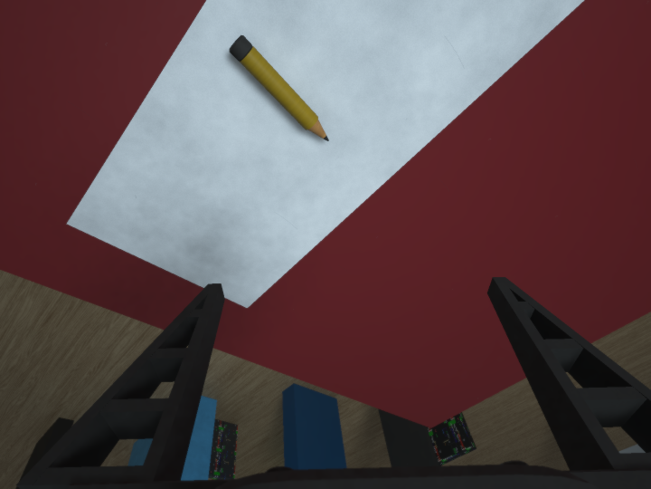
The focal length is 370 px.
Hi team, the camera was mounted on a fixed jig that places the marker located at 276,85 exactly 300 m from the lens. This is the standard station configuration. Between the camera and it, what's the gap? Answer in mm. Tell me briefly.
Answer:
That 300 m doesn't fit this picture. I'd estimate 300mm.
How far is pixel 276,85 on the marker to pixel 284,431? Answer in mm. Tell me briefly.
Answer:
Somewhere around 1954mm.
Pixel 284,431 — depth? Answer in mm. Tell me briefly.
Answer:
It's 1915mm away.
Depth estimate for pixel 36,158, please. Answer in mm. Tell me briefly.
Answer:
It's about 335mm away.
